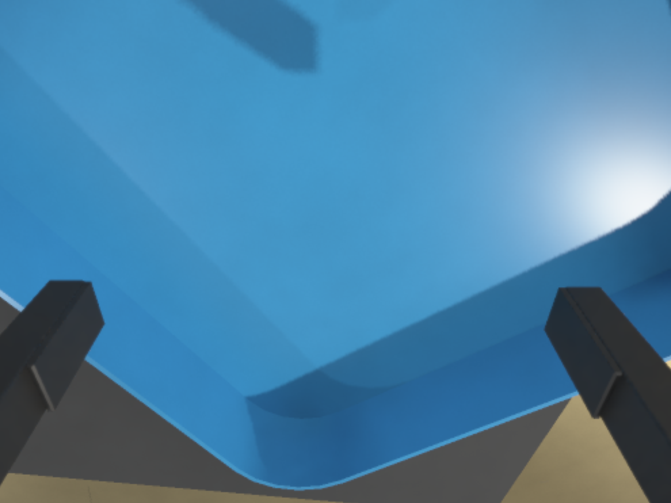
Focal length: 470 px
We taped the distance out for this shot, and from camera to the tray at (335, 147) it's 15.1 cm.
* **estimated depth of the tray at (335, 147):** 15.1 cm.
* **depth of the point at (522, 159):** 15.5 cm.
